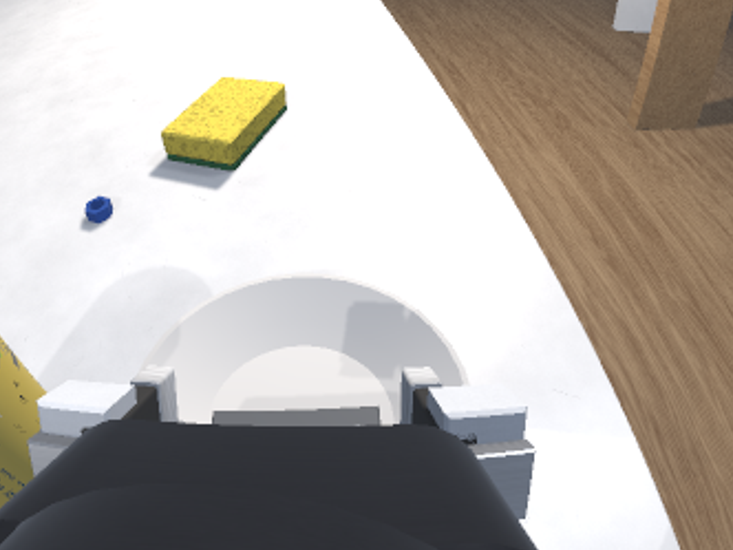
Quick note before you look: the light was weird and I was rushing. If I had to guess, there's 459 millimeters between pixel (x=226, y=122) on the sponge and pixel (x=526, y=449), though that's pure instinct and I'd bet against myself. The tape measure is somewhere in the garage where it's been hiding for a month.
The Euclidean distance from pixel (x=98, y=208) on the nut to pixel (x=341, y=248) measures 194 millimeters.
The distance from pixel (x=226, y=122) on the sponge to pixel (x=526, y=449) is 359 millimeters.
